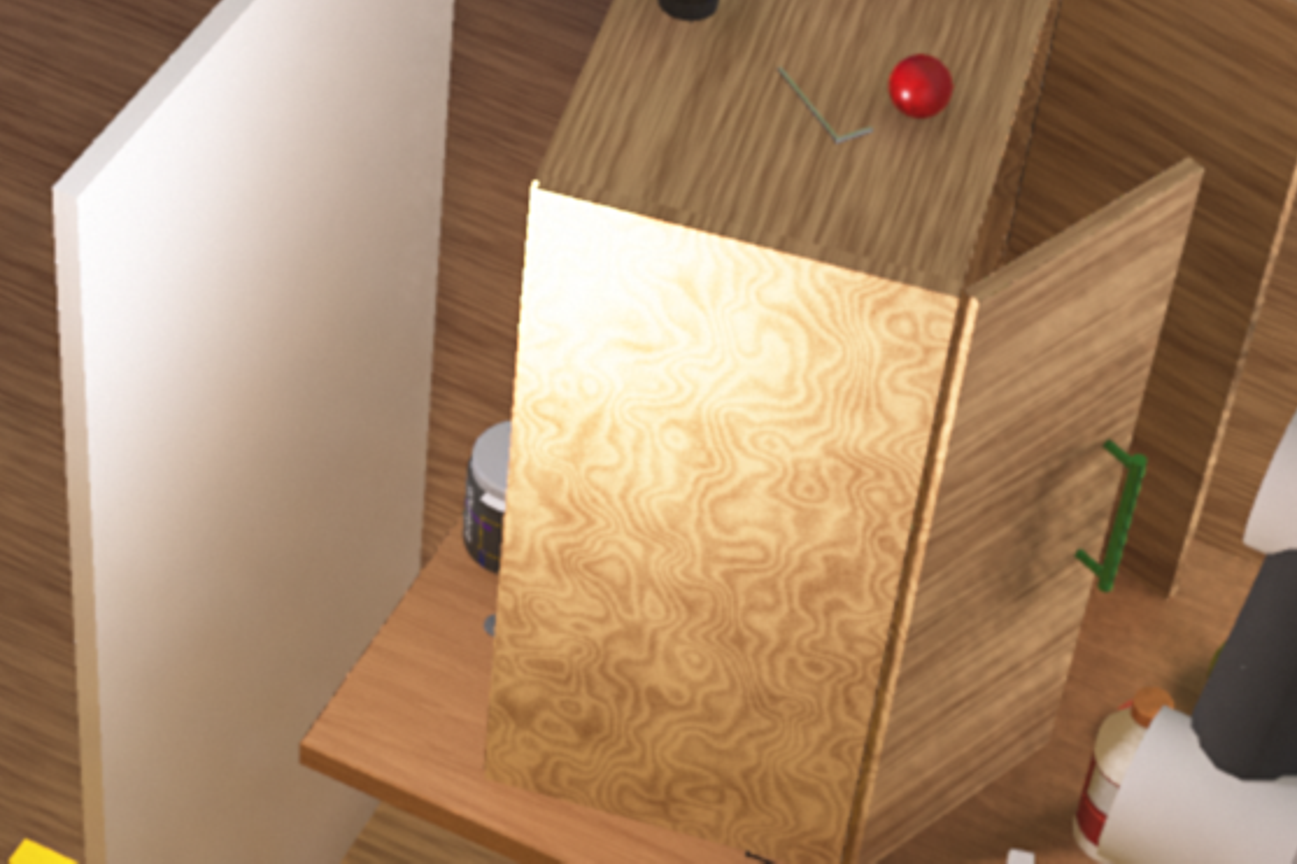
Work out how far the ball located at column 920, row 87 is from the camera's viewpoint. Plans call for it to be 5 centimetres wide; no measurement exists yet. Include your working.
Actual size: about 4.1 cm
Opposite edges: (888, 86), (951, 86)
Size in the image = 951 - 888 = 63 px
Focal length: about 3580 px
Depth = focal length * actual size / size in the image = 3580 * 4.1 / 63 = 233.0 cm
